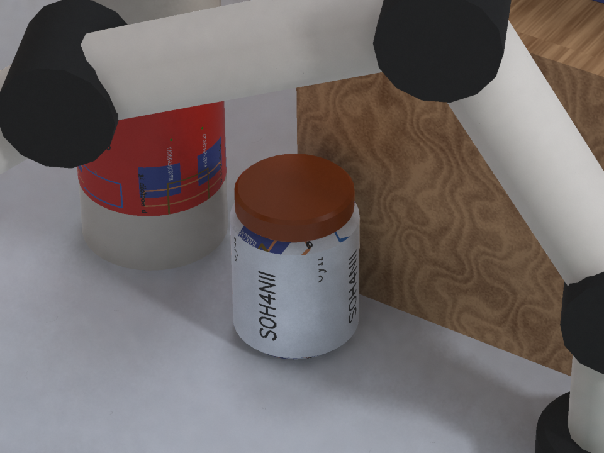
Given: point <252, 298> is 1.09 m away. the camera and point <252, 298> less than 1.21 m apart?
Yes.
